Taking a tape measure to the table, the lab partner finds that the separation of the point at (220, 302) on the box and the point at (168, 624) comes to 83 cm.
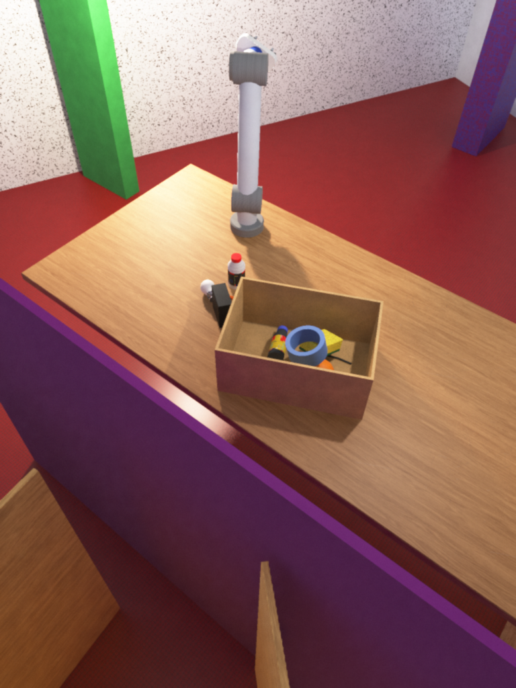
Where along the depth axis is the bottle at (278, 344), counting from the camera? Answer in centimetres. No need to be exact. About 112 cm
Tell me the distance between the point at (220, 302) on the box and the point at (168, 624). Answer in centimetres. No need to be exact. 83 cm
